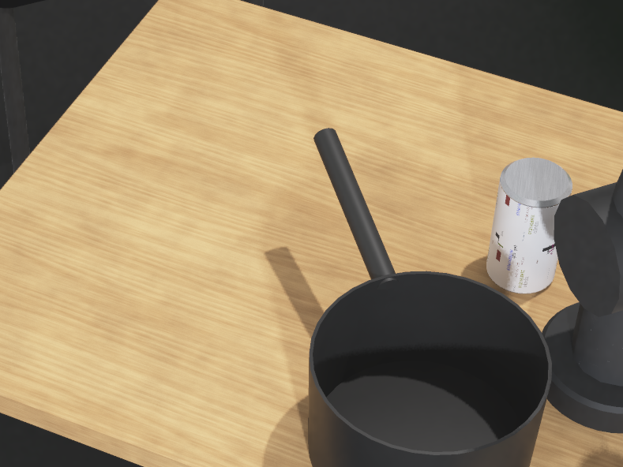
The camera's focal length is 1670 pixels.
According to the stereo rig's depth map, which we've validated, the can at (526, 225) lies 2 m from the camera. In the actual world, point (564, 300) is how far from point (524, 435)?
About 0.36 m.
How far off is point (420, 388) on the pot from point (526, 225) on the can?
About 0.23 m.
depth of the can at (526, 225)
2 m.
